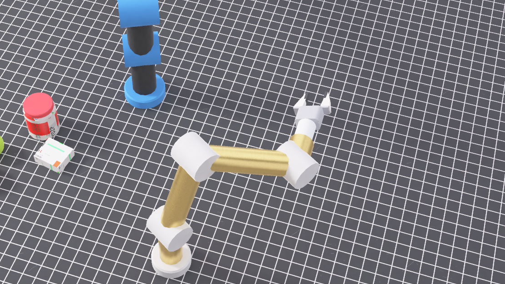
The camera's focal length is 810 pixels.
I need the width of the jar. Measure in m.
0.08 m
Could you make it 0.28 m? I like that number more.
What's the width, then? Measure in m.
0.08 m
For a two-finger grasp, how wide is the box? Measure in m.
0.09 m
